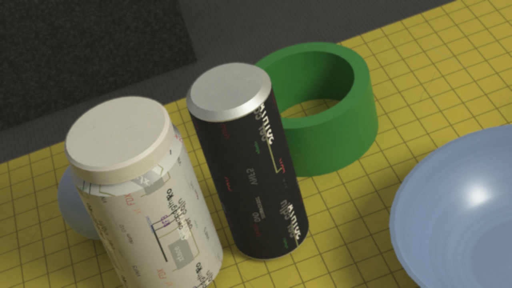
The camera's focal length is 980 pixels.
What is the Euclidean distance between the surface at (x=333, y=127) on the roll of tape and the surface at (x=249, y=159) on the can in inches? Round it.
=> roughly 4 in
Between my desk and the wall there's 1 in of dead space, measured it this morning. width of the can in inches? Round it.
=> I'd say 2 in.
